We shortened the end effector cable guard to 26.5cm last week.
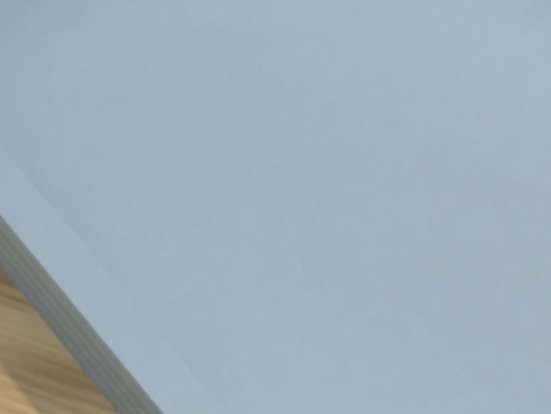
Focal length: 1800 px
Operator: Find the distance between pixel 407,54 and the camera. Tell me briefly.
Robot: 32.6cm.
